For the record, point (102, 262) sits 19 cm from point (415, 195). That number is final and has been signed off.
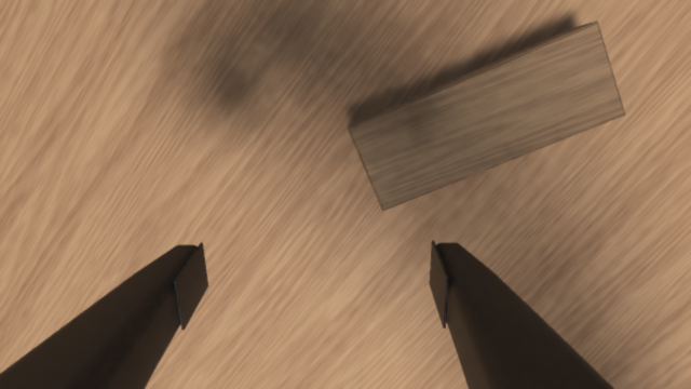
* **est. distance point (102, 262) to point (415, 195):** 19 cm
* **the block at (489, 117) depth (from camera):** 21.3 cm
